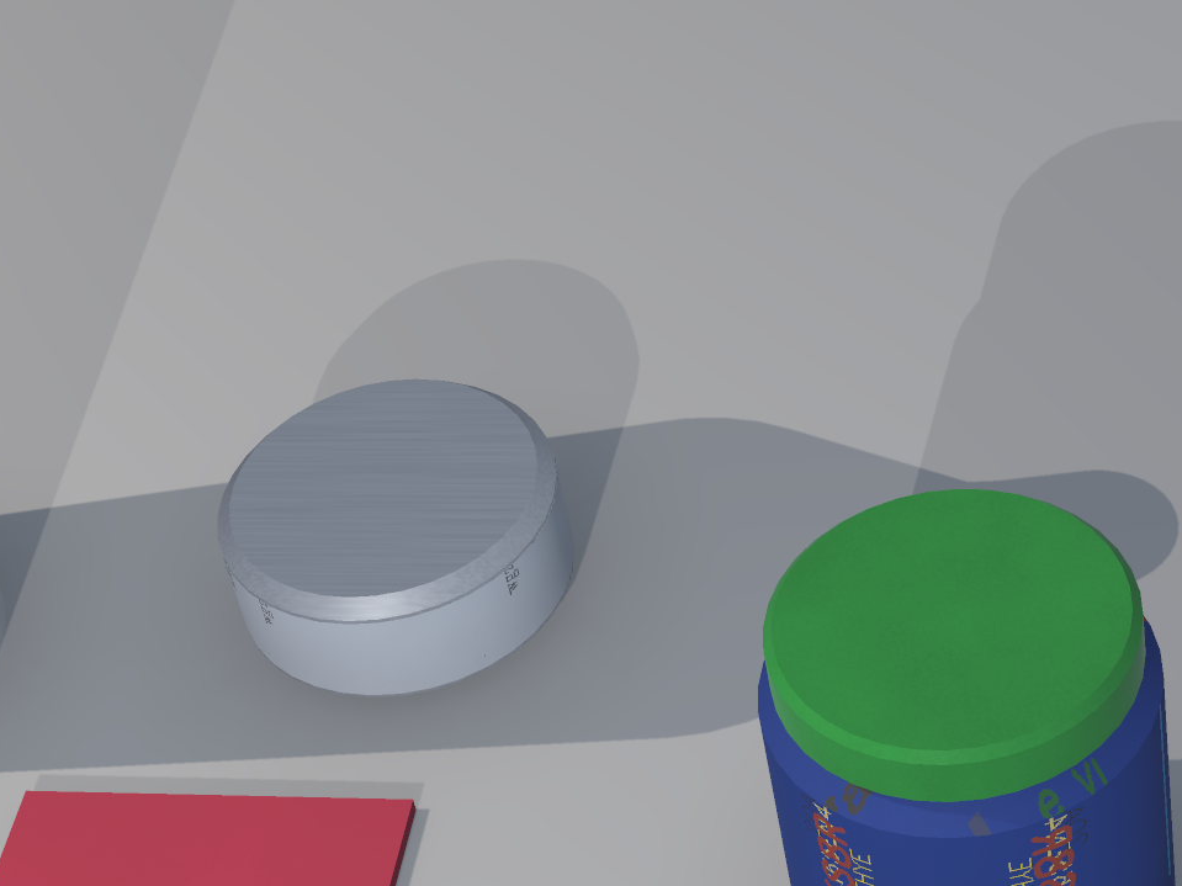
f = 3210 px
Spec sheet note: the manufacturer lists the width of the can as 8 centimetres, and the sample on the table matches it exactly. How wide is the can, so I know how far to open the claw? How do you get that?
Physical span ~ 8.0 cm (given)
Answer: 8.0 cm
